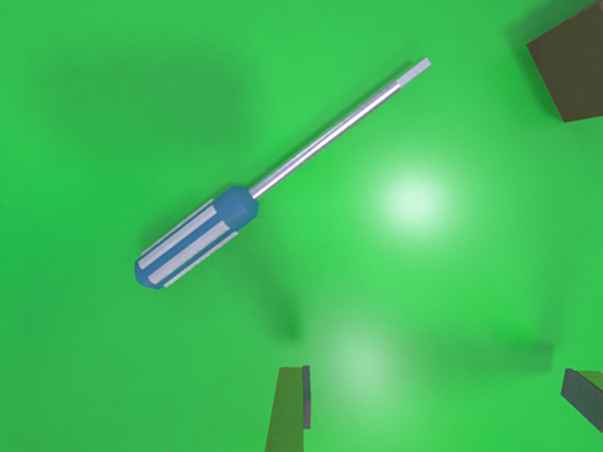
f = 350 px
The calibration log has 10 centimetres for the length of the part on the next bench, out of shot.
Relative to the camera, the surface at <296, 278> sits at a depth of 11.1 centimetres.
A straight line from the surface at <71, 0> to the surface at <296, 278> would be 10.2 centimetres long.
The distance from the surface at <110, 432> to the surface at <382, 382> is 9.5 centimetres.
